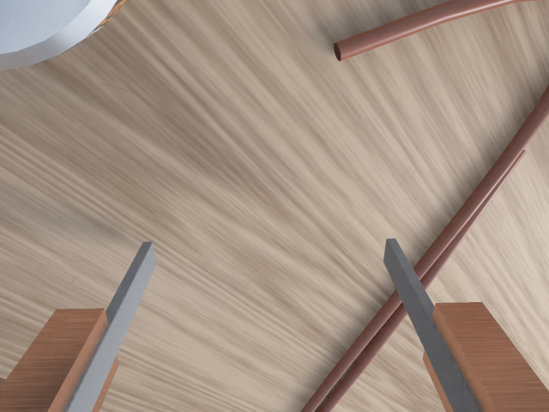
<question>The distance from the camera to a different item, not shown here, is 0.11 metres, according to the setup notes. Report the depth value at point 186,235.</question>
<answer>approximately 0.167 metres</answer>
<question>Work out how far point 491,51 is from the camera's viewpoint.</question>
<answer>approximately 0.155 metres</answer>
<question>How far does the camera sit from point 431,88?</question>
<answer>approximately 0.157 metres</answer>
